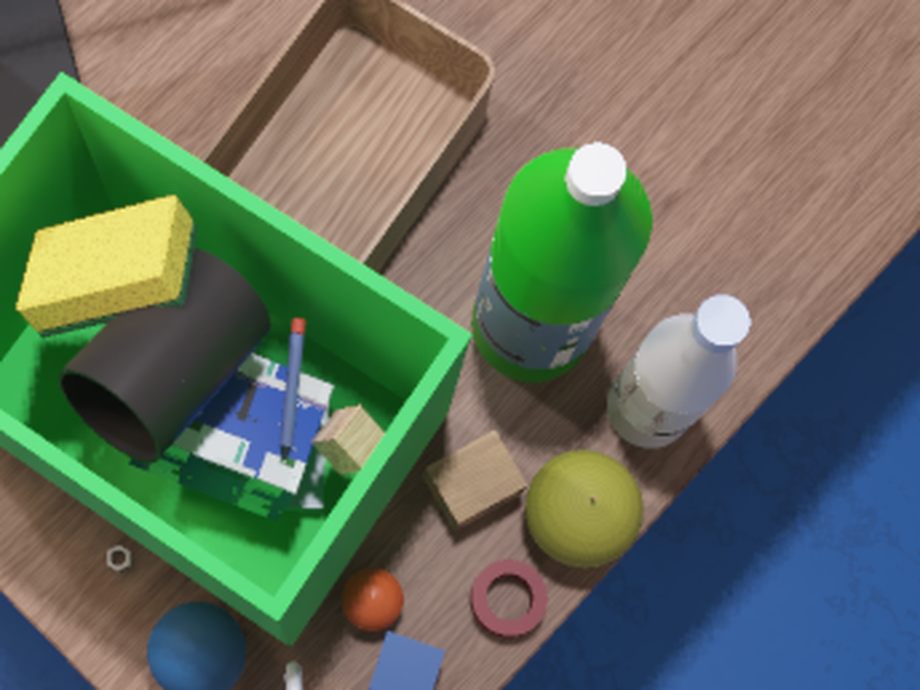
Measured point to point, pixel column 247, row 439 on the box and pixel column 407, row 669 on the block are 19 cm apart.
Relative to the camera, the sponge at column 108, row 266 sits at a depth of 95 cm.
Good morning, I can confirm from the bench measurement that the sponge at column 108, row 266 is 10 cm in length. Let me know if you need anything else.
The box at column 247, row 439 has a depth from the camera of 93 cm.
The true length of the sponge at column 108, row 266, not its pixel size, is 10 cm.
